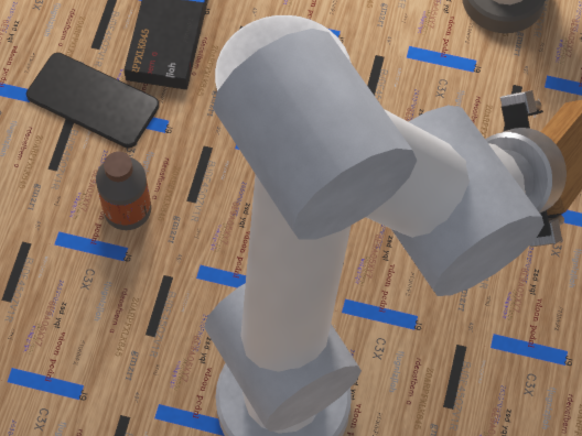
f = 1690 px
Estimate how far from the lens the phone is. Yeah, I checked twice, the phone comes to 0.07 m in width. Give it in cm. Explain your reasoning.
Actual span ≈ 7.0 cm (from the question)
Endpoints: (80, 125), (104, 74)
Apparent span = √((104 - 80)² + (125 - 74)²) = 56 px
Distance from the camera = focal length × actual span / apparent span = 1690 × 7.0 / 56 = 211.2 cm
